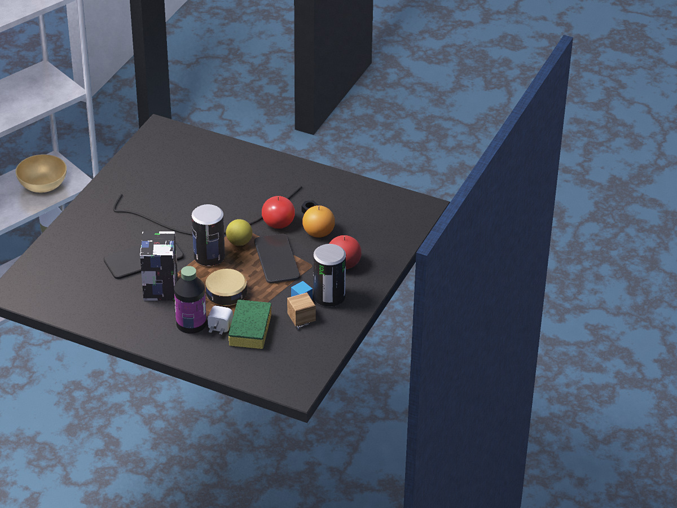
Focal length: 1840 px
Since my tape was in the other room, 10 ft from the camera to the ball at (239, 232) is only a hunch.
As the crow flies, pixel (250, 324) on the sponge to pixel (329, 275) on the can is 0.6 ft.
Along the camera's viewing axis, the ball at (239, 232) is 12.8 ft out.
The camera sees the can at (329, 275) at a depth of 12.2 ft.
